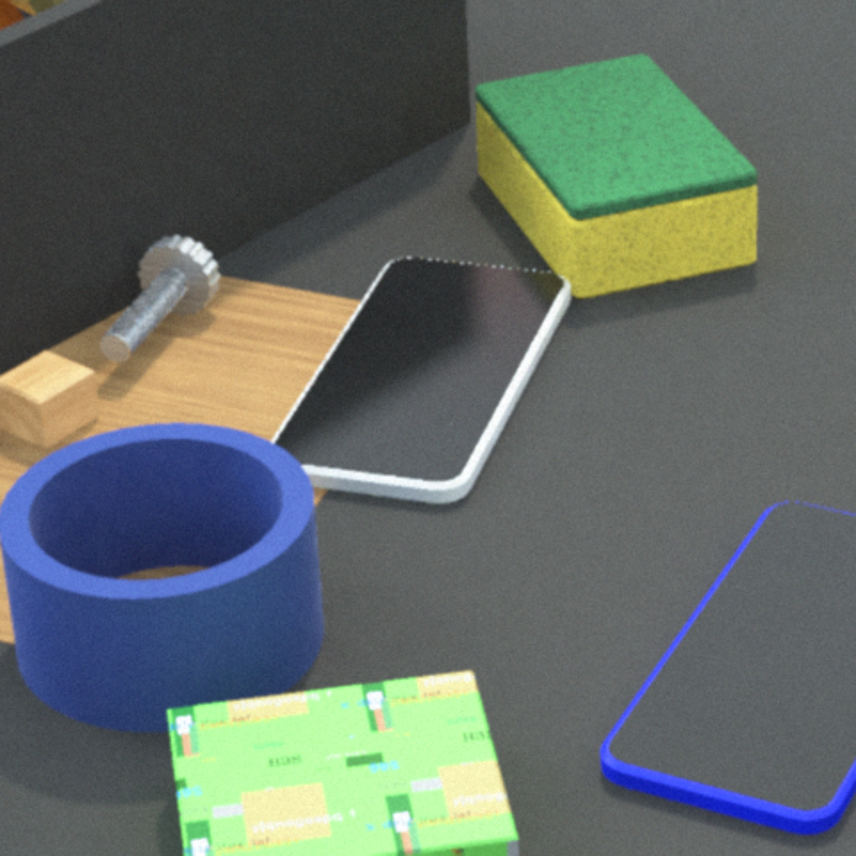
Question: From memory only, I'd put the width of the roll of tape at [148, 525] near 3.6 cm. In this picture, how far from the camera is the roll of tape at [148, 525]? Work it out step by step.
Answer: Real size ≈ 9.1 cm
Edge pixels: (9, 598), (318, 554)
Size in pixels = √((318 - 9)² + (598 - 554)²) = 312 px
Focal length ≈ 2950 px
Distance = focal length · real size / size in pixels = 2950 · 9.1 / 312 = 86.0 cm
